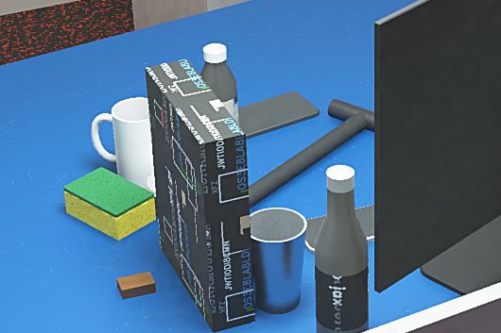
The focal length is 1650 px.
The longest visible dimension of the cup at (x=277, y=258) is 12 cm.
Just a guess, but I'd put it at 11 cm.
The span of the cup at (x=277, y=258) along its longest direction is 12 cm.
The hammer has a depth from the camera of 222 cm.
